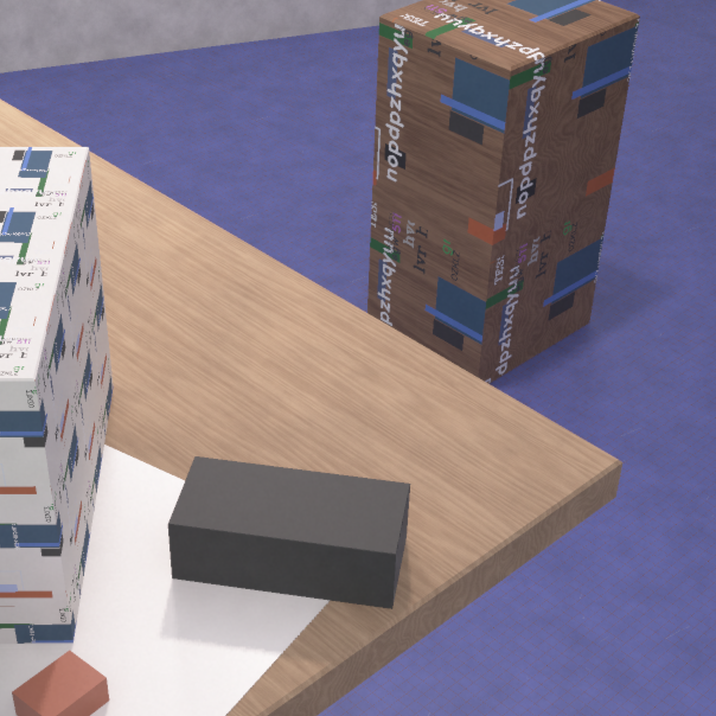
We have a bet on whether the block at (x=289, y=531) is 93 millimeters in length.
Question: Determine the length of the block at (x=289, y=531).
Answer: 111 millimeters

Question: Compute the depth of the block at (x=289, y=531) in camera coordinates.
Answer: 647 millimeters

